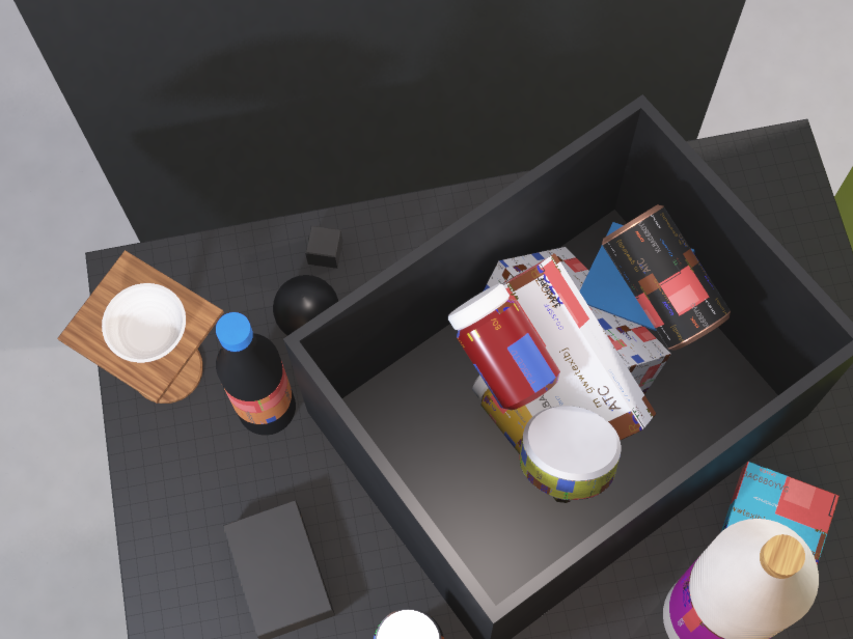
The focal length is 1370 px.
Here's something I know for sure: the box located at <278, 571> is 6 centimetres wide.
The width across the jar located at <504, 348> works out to 4.8 centimetres.
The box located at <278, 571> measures 6 centimetres across.
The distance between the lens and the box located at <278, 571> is 104.4 centimetres.
